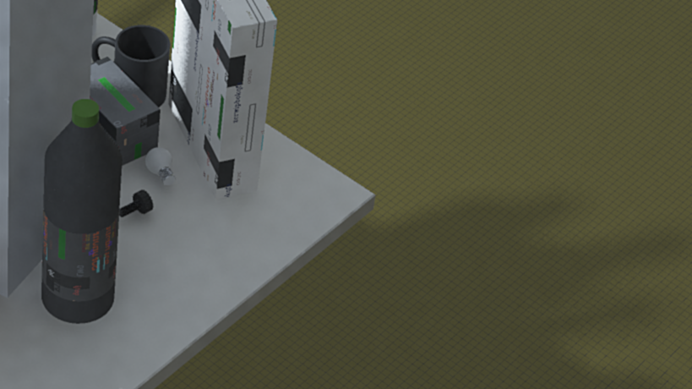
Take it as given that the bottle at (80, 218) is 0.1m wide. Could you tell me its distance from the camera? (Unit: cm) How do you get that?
Actual size ≈ 10.0 cm (your figure)
Endpoints: (43, 209), (118, 213)
Size in pixels = √((118 - 43)² + (213 - 209)²) = 75 px
Focal length ≈ 2180 px
Depth = focal length · actual size / size in pixels = 2180 · 10.0 / 75 = 290.7 cm
